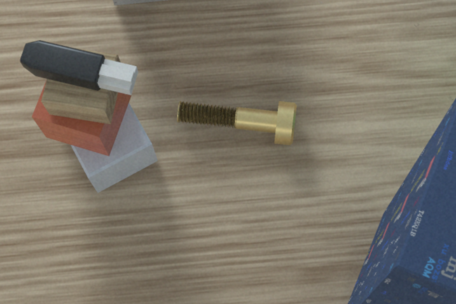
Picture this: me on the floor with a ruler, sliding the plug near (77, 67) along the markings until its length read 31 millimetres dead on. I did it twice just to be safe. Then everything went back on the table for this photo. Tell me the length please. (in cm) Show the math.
Real span = 3.1 cm (your figure)
So the length is 3.1 cm.
